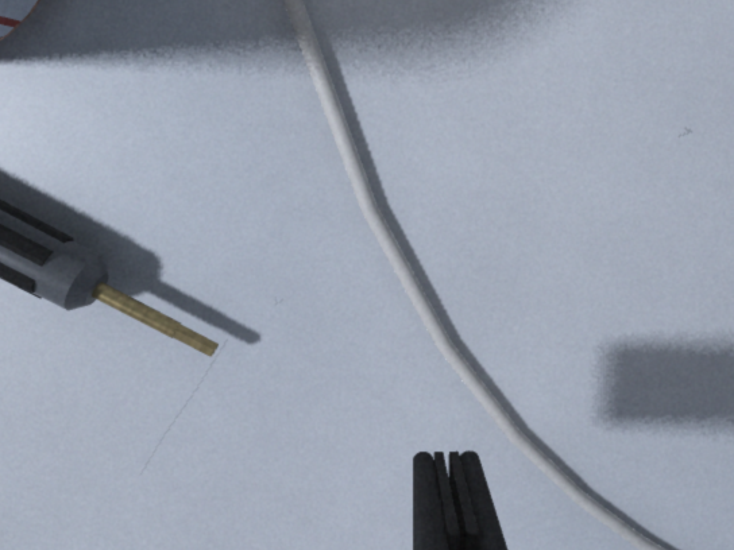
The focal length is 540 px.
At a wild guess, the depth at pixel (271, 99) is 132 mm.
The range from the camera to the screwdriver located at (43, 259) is 118 mm.
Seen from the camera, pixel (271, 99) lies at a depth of 120 mm.
